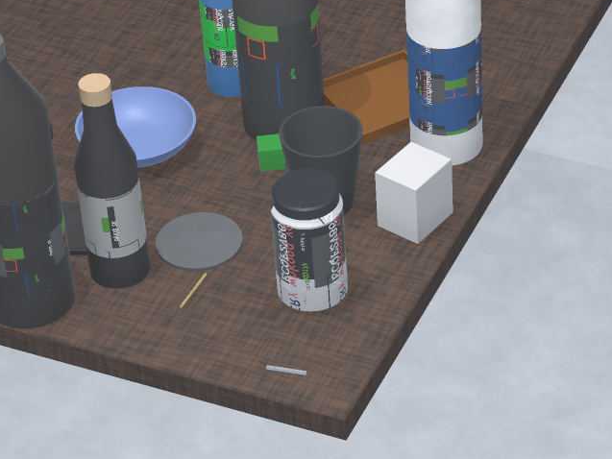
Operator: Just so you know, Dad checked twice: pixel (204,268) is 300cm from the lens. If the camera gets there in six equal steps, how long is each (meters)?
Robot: 0.5 metres.
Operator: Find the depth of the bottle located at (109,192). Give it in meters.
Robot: 2.89 metres.
